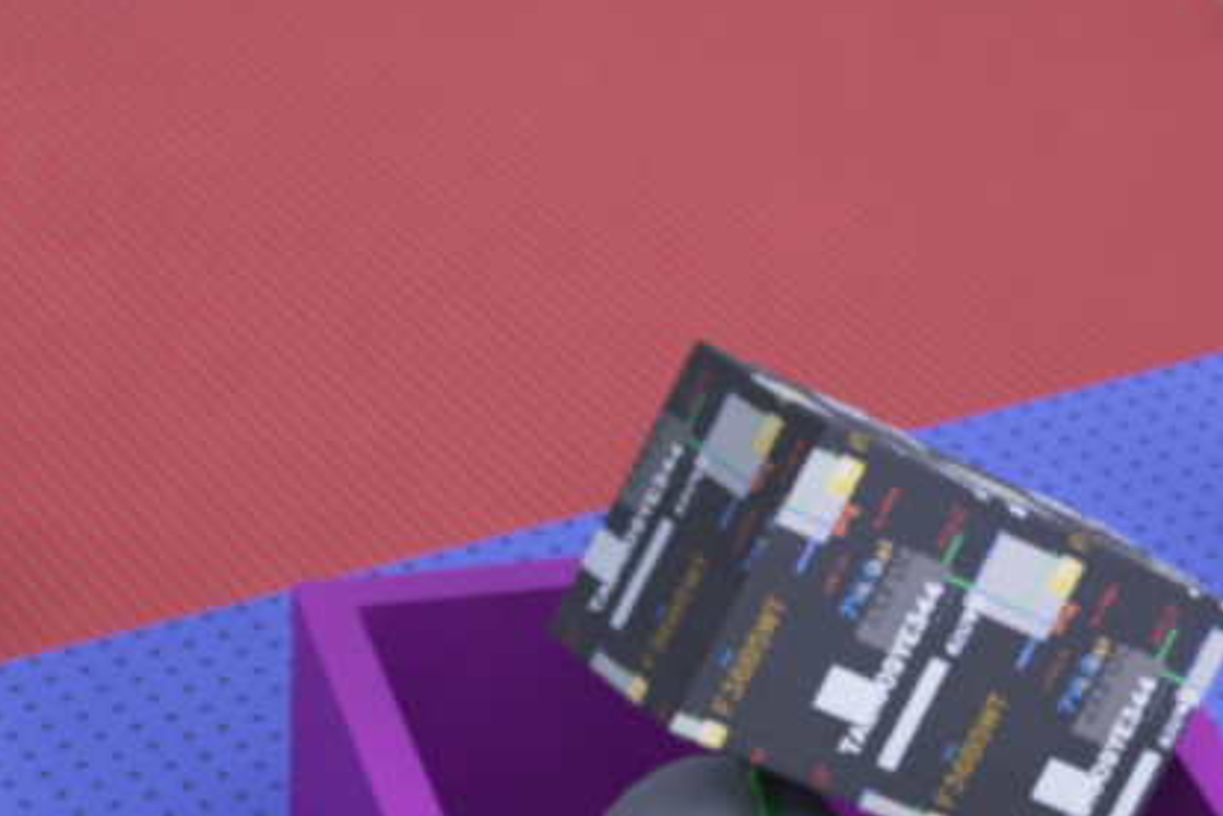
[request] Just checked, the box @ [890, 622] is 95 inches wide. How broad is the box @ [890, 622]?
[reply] 95 inches can't be right. It looks like about 3.1 inches.
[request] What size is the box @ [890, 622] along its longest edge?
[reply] 5.5 inches
